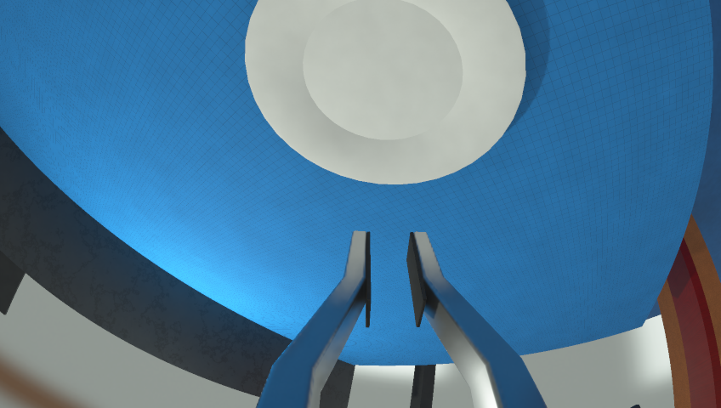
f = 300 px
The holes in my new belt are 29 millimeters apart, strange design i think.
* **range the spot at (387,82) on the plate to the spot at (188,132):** 249 millimeters.
